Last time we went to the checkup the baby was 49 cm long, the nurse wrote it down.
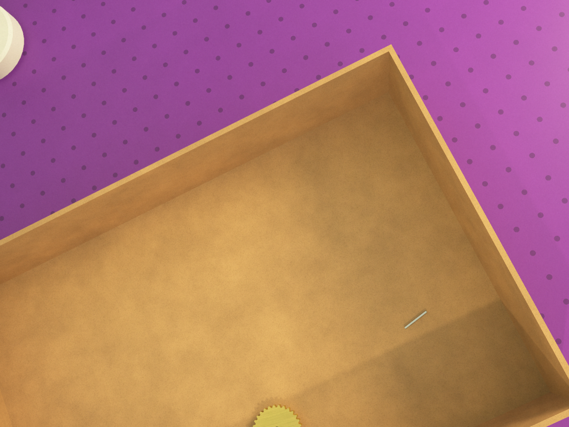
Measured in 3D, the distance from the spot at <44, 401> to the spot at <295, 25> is 56.1 cm.
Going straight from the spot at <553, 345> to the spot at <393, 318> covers 18.8 cm.
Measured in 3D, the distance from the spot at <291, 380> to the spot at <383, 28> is 44.4 cm.
